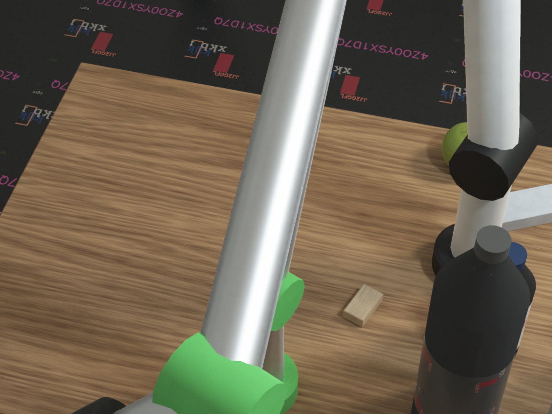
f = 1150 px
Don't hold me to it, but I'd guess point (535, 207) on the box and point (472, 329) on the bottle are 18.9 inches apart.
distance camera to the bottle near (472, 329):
40.1 inches
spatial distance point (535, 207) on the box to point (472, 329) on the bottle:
16 inches
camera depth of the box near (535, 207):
54.5 inches
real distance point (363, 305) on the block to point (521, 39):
65.1 inches
